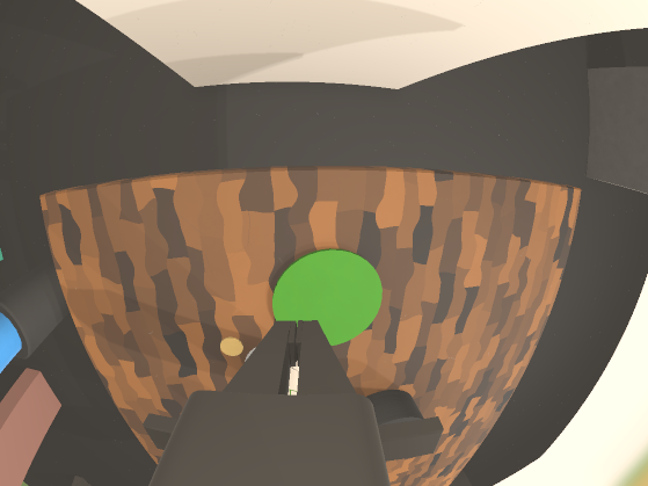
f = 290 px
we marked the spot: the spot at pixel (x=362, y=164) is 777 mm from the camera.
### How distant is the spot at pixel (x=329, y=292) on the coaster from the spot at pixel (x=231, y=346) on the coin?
93 mm

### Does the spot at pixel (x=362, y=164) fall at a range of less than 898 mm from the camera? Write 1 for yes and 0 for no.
1

